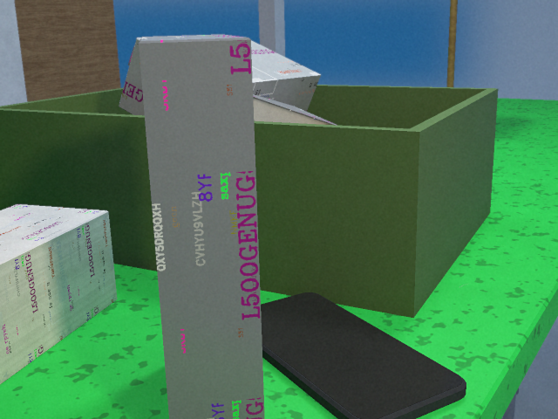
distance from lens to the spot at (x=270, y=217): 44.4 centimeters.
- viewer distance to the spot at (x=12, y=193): 55.7 centimeters
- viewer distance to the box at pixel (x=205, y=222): 25.4 centimeters
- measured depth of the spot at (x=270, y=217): 44.4 centimeters
